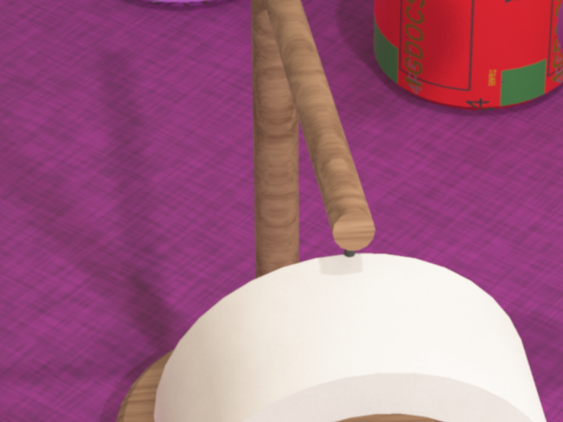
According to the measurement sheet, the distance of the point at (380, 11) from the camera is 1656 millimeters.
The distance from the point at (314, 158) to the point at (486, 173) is 543 millimeters.
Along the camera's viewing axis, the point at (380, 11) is 1656 millimeters out.
